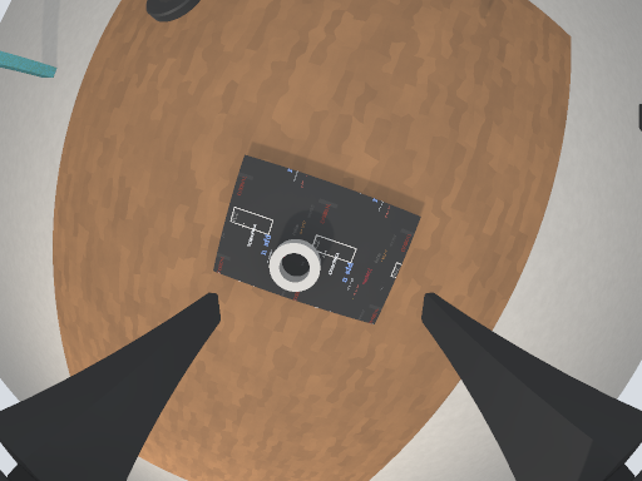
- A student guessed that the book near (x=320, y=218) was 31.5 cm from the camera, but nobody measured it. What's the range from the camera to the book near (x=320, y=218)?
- 28.1 cm.
